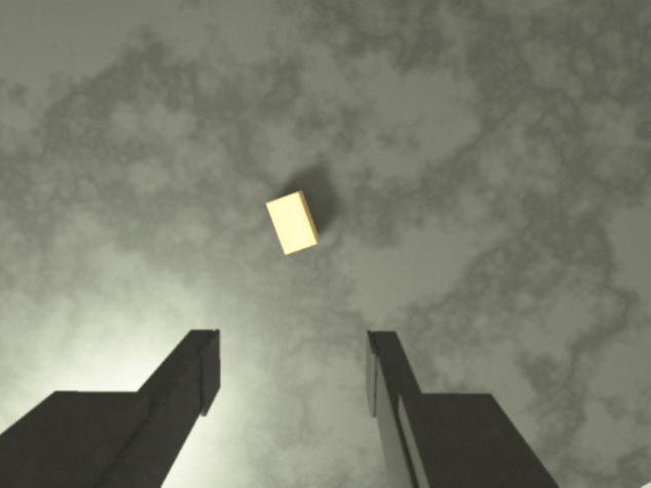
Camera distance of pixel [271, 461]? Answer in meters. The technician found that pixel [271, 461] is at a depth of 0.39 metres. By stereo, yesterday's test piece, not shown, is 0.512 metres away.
0.39 metres
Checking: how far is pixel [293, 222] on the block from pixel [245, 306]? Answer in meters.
0.079 metres
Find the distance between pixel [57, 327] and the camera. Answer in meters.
0.382 metres
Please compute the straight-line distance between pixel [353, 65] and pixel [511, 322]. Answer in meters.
0.211 metres
